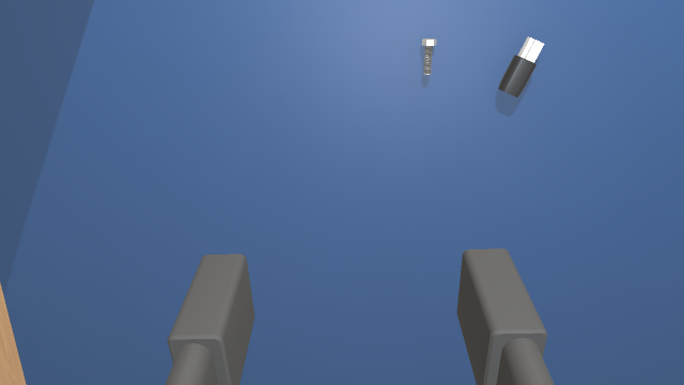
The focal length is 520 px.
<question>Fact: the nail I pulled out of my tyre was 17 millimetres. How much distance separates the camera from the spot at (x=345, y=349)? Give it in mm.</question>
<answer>Roughly 494 millimetres.</answer>
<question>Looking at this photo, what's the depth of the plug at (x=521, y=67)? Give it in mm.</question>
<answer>Roughly 383 millimetres from the viewpoint.</answer>
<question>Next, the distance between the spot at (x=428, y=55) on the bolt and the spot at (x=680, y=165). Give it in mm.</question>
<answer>The distance is about 232 millimetres.</answer>
